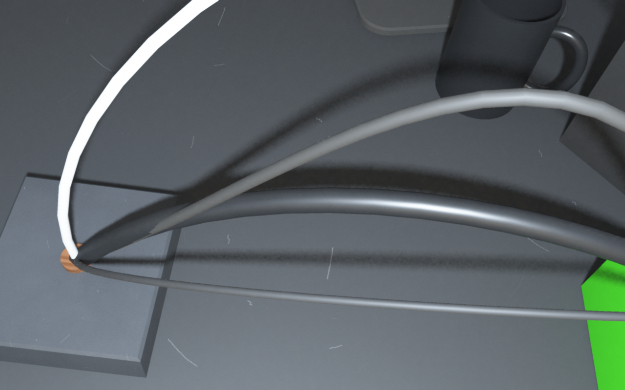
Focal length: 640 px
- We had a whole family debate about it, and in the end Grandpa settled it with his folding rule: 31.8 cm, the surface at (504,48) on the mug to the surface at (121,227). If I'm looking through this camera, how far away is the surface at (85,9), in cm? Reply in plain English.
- The camera is 59.9 cm from the surface at (85,9).
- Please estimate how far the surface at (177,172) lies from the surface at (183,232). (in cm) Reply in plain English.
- 5.5 cm
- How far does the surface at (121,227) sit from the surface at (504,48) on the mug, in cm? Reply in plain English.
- It's 31.8 cm.
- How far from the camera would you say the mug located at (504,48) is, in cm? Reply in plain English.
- The camera is 50.2 cm from the mug located at (504,48).
